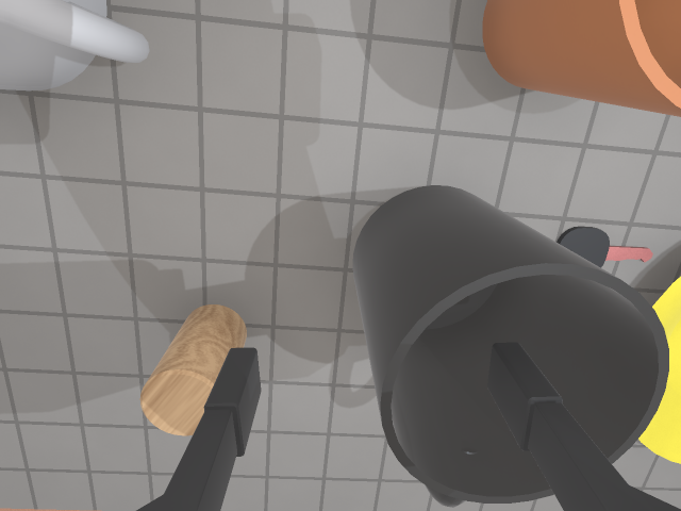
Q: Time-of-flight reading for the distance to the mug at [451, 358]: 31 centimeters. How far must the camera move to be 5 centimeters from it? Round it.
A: 26 centimeters.
